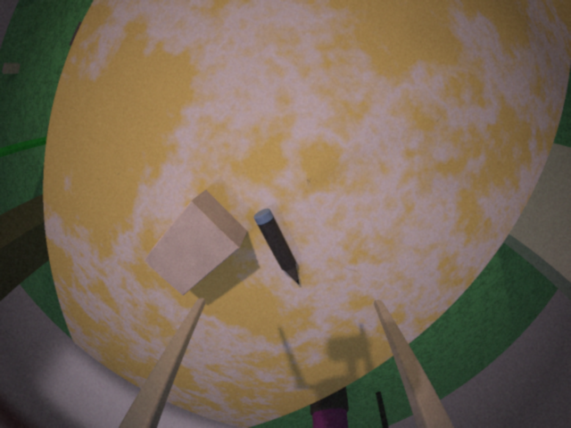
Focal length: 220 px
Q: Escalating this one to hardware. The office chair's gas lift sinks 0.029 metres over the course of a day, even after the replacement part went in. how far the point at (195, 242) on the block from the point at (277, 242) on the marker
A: ~0.072 metres
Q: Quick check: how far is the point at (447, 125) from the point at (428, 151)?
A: ~0.035 metres
